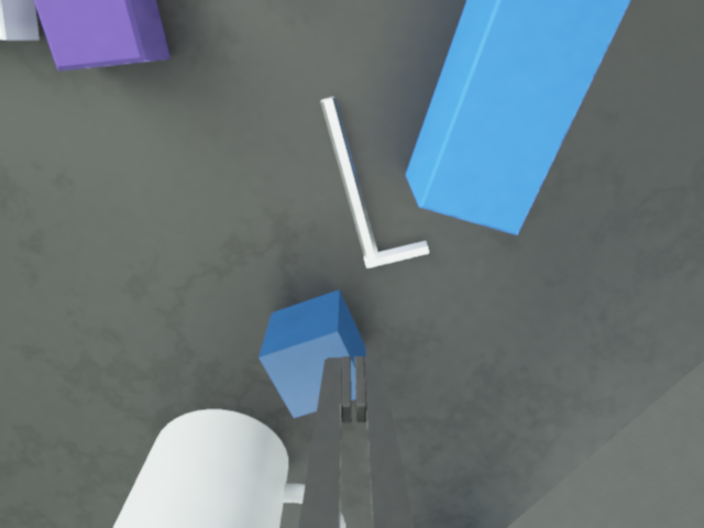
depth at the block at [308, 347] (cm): 20.5
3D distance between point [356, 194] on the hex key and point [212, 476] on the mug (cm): 15.5
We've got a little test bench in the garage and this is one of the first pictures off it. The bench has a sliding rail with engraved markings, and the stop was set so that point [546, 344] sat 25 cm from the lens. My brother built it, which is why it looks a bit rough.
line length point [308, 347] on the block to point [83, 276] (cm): 12.2
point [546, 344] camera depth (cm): 25
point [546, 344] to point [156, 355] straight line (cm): 21.1
